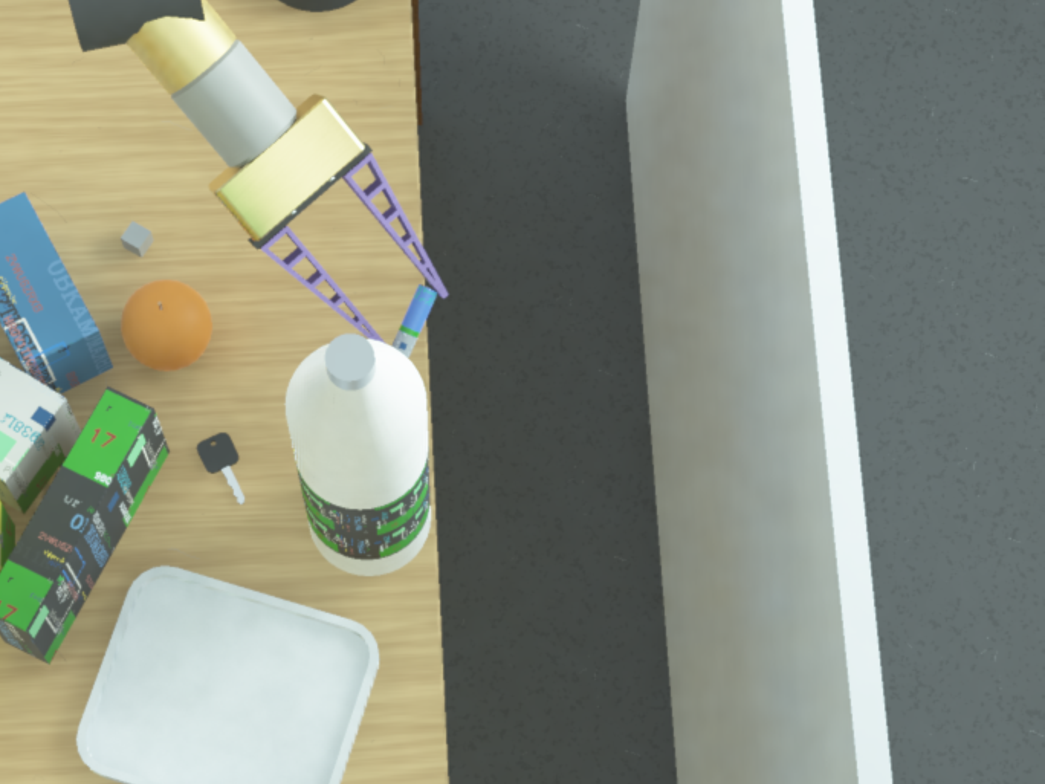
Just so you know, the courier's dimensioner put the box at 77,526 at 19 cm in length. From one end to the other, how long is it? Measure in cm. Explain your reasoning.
Physical span = 19.0 cm (from the question)
So the length is 19.0 cm.
